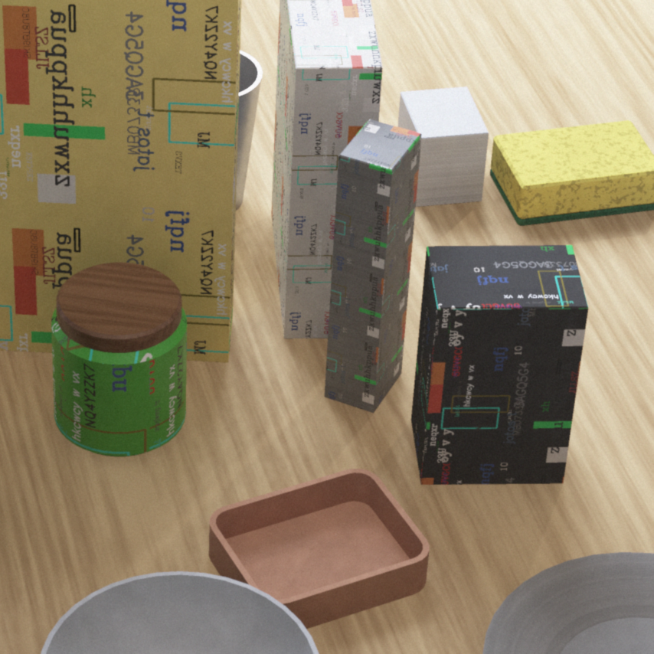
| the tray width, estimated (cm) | 12 |
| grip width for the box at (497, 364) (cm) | 11 |
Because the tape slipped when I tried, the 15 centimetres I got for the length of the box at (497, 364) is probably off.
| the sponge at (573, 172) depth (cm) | 180 |
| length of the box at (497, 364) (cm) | 16 |
